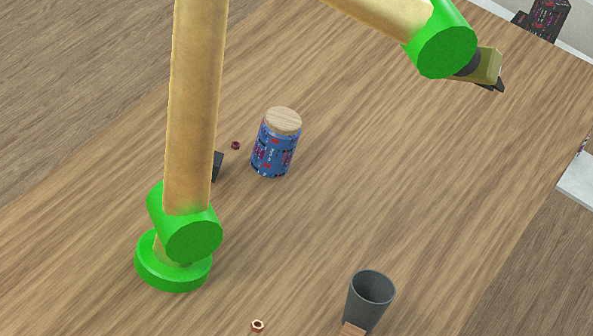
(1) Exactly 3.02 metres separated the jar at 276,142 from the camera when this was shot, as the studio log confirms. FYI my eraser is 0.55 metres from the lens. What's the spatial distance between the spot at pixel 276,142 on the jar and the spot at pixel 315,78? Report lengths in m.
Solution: 0.49 metres
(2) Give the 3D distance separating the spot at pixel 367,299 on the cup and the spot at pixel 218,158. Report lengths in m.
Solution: 0.51 metres
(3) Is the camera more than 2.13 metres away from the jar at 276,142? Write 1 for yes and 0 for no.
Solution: 1
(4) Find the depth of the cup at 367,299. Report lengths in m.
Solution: 2.81 metres
